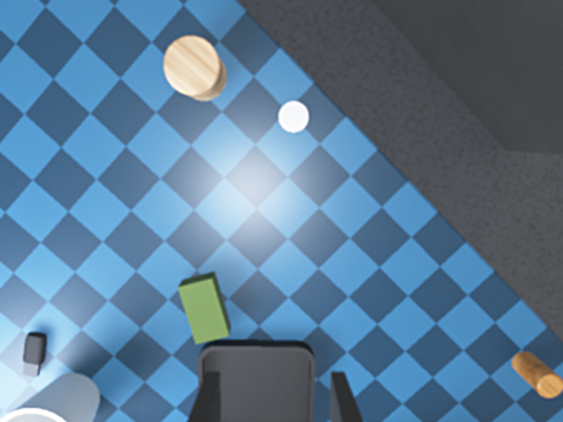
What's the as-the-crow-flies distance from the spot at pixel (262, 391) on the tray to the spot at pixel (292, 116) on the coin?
~244 millimetres

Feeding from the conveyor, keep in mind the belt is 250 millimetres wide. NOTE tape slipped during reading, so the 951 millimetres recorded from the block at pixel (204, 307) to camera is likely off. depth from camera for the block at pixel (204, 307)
~401 millimetres

